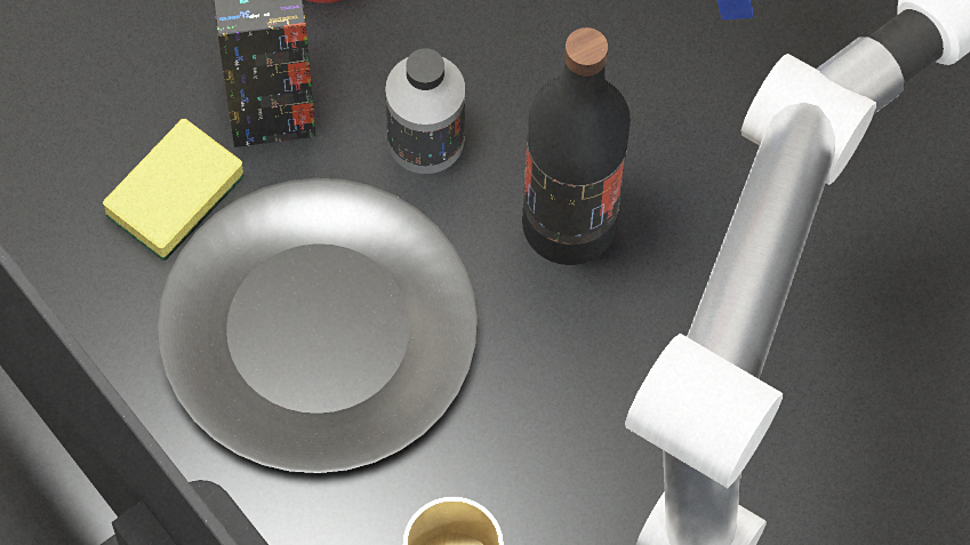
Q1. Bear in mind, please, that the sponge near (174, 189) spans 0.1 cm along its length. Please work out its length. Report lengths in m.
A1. About 0.1 m, going by the photo. Is 0.1 cm a typo?

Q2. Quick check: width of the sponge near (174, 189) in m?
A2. Around 0.07 m across.

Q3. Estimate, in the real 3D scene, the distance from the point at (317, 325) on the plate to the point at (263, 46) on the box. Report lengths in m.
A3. Around 0.23 m, point to point.

